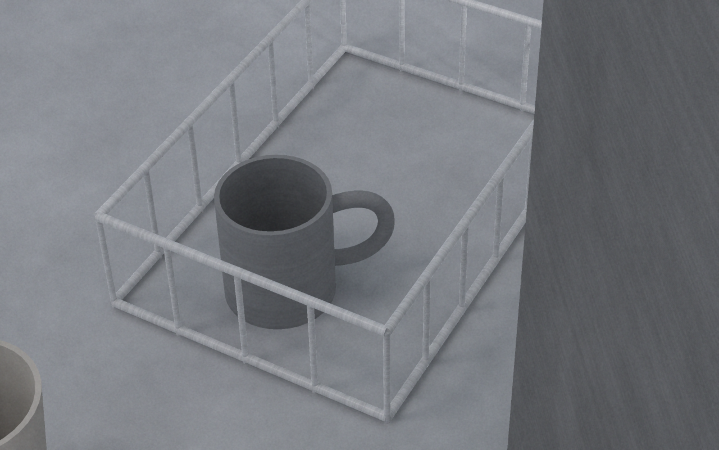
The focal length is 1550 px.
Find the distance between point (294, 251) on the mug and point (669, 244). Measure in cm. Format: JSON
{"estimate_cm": 41.5}
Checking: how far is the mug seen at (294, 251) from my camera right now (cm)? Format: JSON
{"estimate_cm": 86}
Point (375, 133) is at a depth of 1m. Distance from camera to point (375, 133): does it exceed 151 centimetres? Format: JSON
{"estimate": false}
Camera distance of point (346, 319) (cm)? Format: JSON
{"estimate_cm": 78.6}
